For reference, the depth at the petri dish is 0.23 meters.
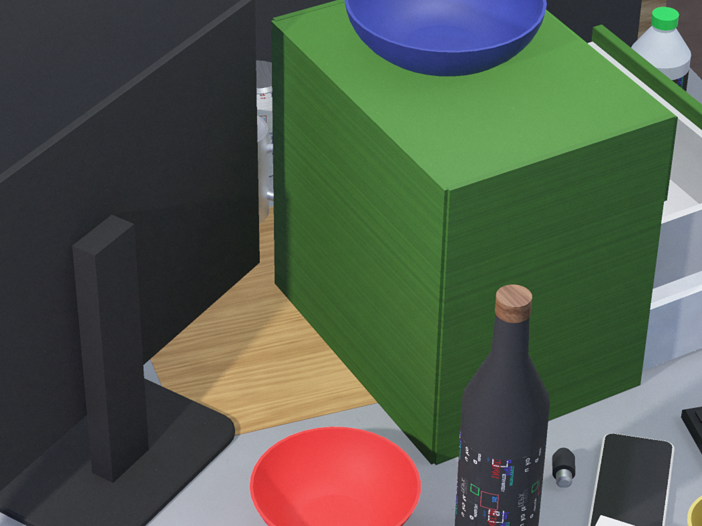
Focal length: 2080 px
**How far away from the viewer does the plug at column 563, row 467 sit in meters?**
The camera is 1.97 meters from the plug at column 563, row 467.

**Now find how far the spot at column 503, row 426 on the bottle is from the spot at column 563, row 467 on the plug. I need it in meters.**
Straight line: 0.23 meters.

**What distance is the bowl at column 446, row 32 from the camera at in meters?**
2 meters or so.

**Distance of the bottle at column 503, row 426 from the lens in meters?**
1.77 meters from the camera.

